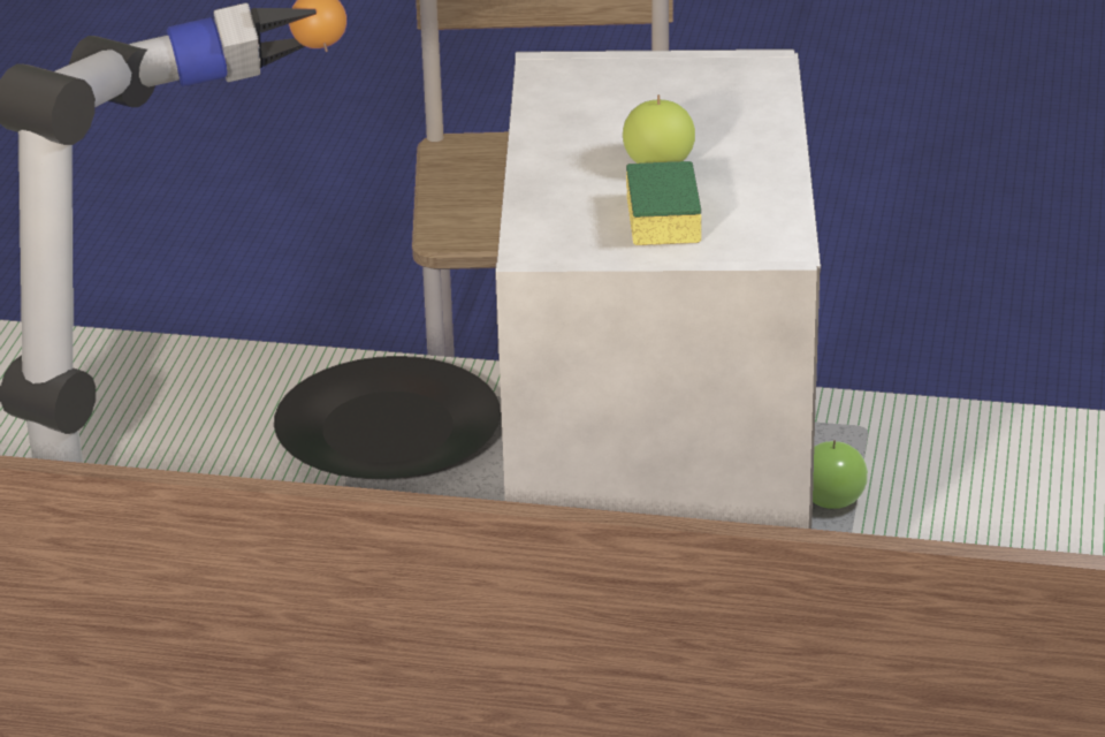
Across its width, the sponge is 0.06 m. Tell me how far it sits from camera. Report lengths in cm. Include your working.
Actual span = 6.0 cm (as stated)
Edge pixels: (628, 204), (699, 201)
Span in the image = √((699 − 628)² + (204 − 201)²) = 71 px
Focal length ≈ 2790 px
Depth = focal length × actual span ÷ span in the image = 2790 × 6.0 ÷ 71 = 235.8 cm
